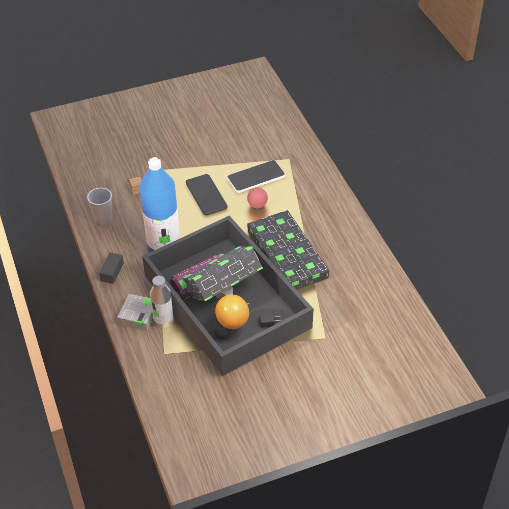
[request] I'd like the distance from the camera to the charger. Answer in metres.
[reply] Estimated at 2.45 m.
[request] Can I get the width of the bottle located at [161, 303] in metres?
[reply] 0.05 m or so.
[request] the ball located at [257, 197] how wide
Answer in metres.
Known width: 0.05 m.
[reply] 0.05 m wide.
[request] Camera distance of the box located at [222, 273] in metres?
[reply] That's 2.25 m.
